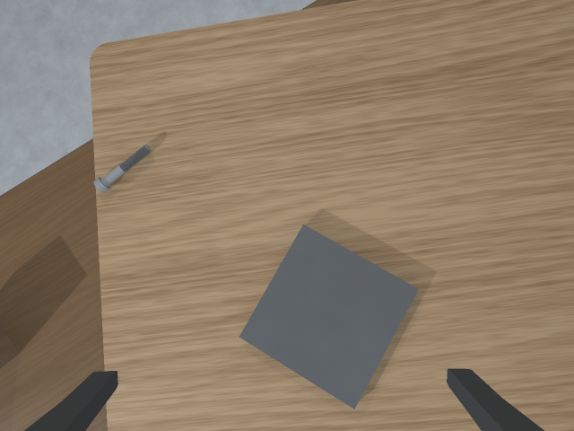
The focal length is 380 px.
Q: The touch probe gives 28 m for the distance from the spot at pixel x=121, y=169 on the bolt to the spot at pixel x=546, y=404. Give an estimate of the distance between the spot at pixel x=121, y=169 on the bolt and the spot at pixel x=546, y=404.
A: About 28.1 cm, going by the photo. Is 28 m a typo?
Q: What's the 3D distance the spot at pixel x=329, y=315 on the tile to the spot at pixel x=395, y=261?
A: ~5.1 cm
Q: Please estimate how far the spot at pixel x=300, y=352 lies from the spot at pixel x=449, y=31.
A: 21.8 cm
